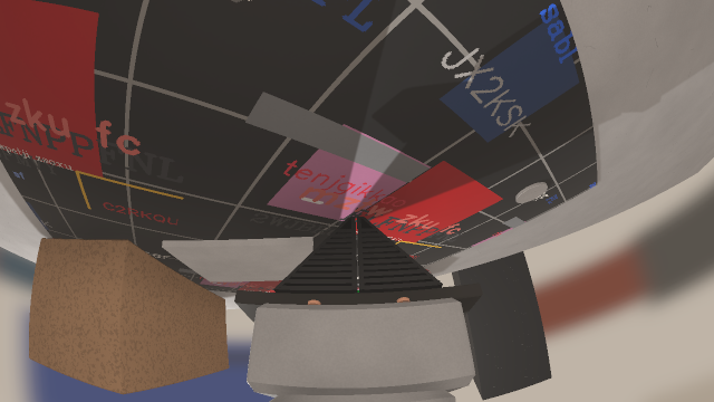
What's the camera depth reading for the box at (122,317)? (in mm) 105 mm
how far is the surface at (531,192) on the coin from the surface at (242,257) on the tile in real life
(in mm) 185 mm
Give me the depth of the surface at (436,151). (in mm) 97 mm
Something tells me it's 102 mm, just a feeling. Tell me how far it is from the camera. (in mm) 97 mm
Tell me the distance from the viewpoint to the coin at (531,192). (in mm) 140 mm
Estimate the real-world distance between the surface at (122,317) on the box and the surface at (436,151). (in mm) 188 mm
